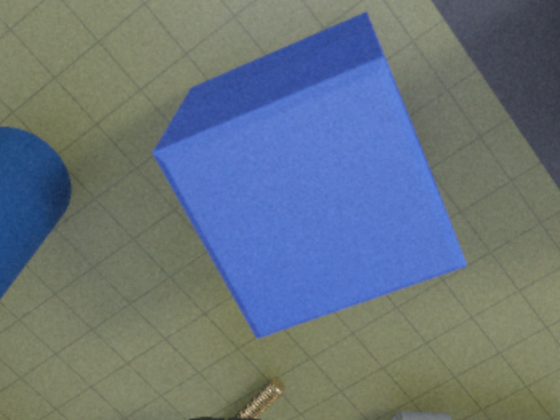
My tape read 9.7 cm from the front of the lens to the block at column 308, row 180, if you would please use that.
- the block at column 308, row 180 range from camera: 9.7 cm.
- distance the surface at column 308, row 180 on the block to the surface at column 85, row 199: 6.2 cm.
